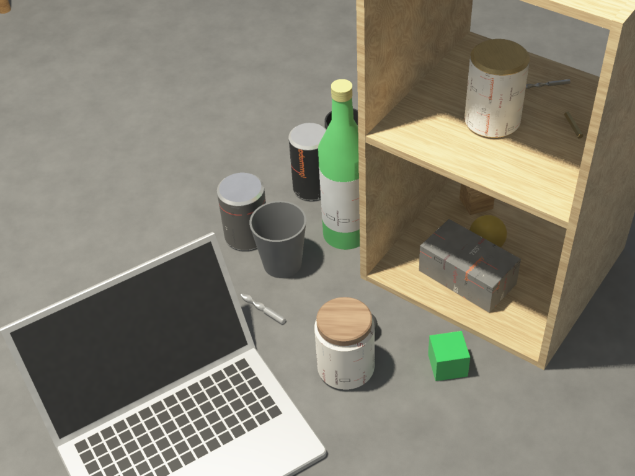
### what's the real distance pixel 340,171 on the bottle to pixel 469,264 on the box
~0.23 metres

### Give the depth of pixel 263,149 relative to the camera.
~1.7 metres

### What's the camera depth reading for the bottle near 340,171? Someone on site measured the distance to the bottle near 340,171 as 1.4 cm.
1.4 cm can't be right. It looks like about 1.4 metres.

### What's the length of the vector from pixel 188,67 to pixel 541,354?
~0.94 metres

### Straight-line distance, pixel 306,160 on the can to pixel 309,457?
~0.5 metres

